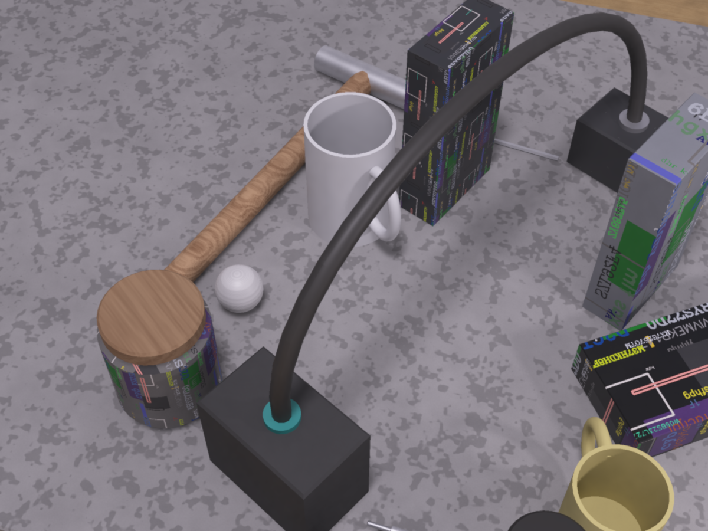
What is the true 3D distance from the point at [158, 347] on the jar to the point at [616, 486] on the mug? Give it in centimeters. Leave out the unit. 33.8
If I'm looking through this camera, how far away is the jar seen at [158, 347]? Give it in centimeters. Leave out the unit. 69.8
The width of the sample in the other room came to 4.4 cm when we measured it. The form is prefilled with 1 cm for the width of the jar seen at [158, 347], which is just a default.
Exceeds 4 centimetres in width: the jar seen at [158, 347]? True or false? True
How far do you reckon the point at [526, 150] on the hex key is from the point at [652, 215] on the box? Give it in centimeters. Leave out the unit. 24.6
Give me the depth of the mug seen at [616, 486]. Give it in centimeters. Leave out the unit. 71.9
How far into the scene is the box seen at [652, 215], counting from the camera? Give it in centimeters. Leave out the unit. 72.3
